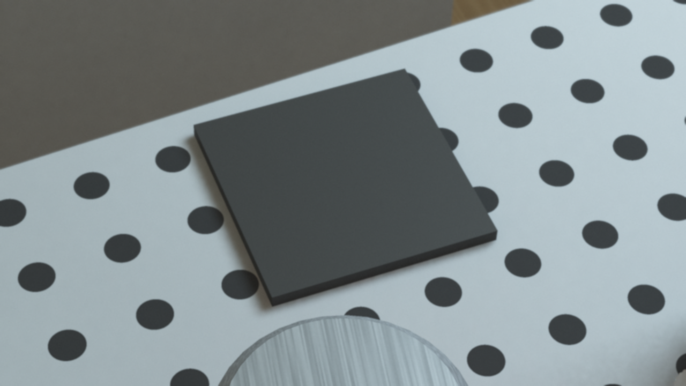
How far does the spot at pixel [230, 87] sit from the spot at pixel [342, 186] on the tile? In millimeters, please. 364
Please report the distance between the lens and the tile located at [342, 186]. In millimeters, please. 669
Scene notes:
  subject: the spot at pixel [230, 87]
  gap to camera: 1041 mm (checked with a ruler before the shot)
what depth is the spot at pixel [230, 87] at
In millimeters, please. 1041
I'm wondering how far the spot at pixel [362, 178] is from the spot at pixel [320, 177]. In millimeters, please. 16
